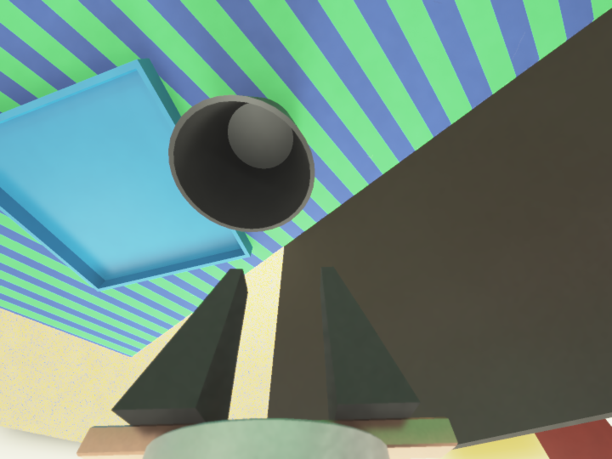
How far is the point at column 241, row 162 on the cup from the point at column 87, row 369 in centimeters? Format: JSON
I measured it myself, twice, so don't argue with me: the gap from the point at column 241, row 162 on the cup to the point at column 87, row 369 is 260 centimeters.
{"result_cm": 260}
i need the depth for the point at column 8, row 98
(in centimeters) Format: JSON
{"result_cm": 20}
